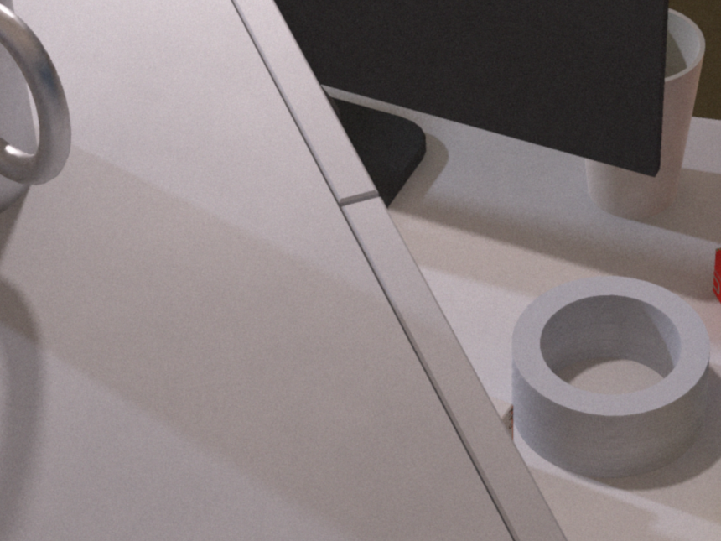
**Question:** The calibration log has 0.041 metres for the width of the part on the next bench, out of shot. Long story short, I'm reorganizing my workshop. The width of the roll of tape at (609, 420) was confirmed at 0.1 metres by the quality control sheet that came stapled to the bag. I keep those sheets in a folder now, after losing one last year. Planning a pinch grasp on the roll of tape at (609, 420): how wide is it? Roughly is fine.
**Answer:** No need to estimate: it's 0.1 metres.

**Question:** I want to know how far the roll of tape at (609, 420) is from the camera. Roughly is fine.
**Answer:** It's 1.2 metres away.

